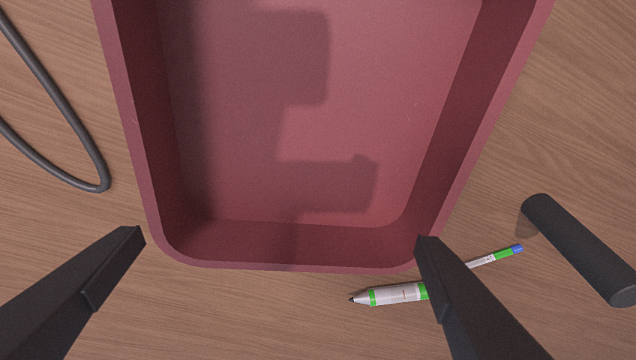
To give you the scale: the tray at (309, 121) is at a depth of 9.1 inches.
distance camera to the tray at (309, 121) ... 9.1 inches
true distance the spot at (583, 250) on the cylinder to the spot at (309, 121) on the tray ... 9.4 inches
